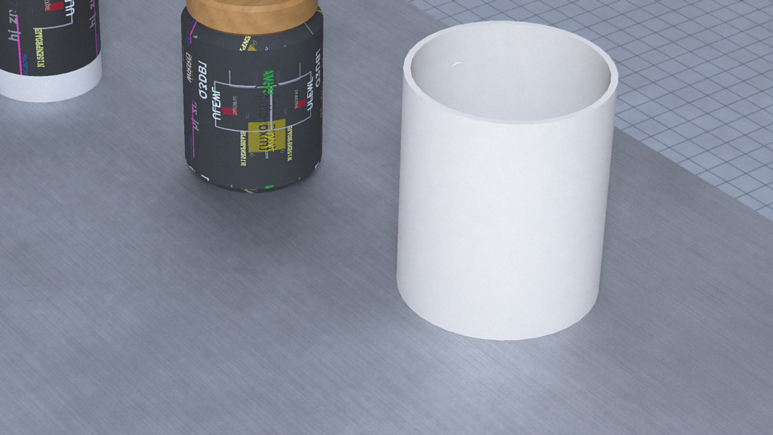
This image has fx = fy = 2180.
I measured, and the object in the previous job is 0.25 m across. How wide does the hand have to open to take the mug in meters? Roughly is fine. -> The true width of the mug is 0.09 m.
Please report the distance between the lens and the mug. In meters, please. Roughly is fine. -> The range from the camera to the mug is 0.89 m.
